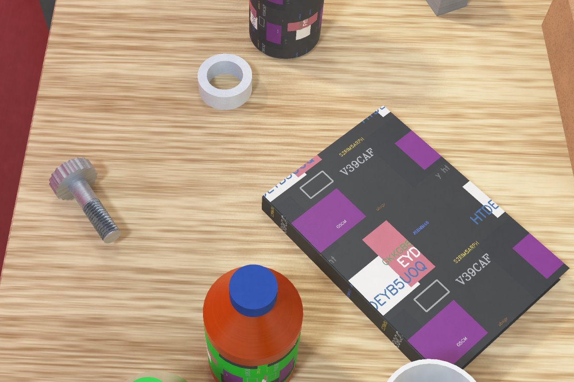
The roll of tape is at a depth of 0.762 metres.
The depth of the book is 0.658 metres.
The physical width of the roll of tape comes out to 0.047 metres.
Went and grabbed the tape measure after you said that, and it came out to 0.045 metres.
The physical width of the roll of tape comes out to 0.045 metres.
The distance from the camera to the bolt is 0.655 metres.
